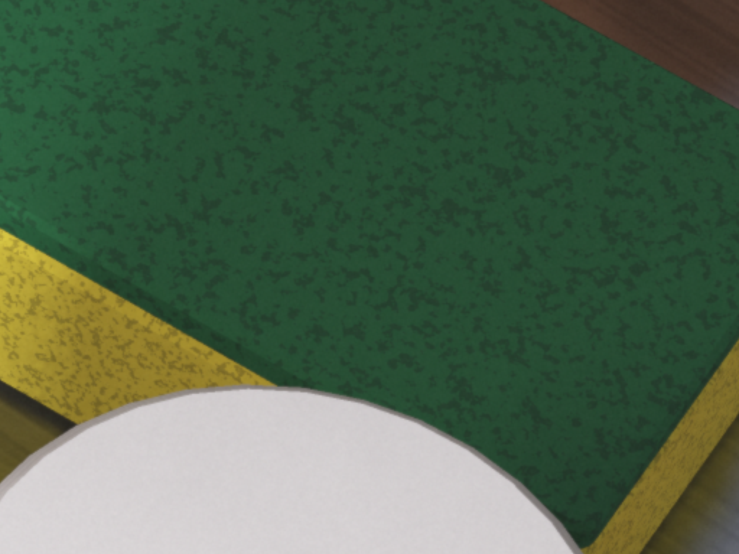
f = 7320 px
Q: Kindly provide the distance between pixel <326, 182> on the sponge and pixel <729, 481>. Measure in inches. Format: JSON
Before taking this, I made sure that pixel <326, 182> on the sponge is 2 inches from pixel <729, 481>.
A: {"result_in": 2}
